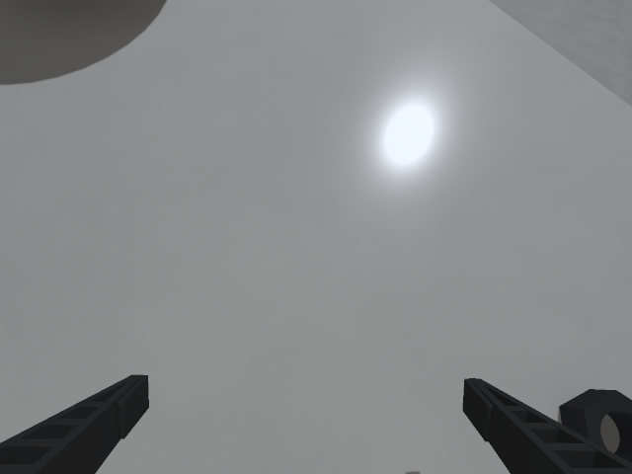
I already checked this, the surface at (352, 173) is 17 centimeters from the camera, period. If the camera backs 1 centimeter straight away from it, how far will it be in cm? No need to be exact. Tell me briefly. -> It works out to 18 centimeters.
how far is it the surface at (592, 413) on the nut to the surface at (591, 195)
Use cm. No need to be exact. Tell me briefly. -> I get 10 centimeters.
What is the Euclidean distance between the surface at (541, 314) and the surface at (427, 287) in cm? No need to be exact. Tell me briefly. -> It comes to 5 centimeters.
